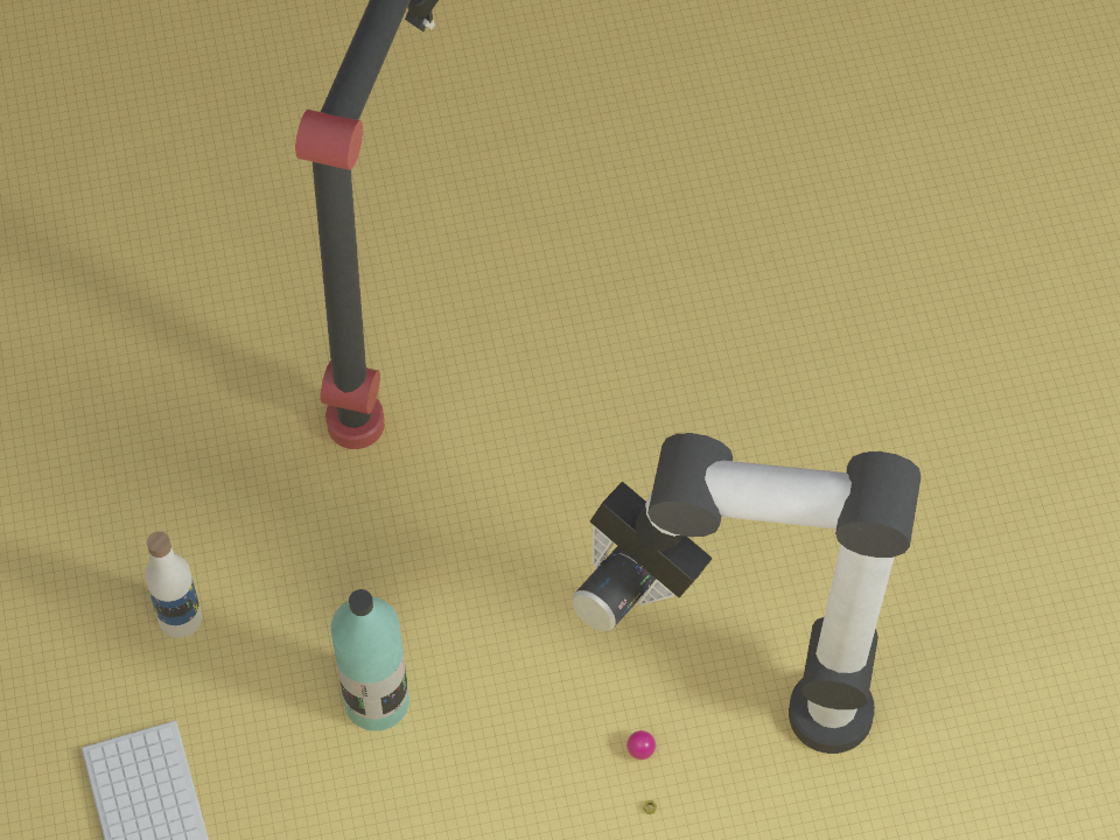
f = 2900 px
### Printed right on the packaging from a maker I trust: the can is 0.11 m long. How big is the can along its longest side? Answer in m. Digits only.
0.11

